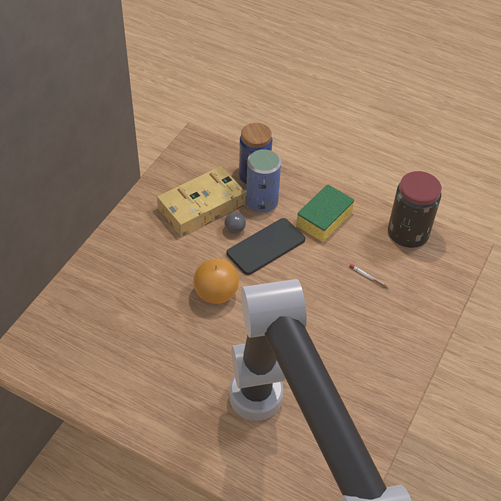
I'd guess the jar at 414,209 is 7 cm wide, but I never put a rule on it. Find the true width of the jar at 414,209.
Just about 8 cm.

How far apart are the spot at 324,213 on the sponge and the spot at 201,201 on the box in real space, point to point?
The distance is about 25 cm.

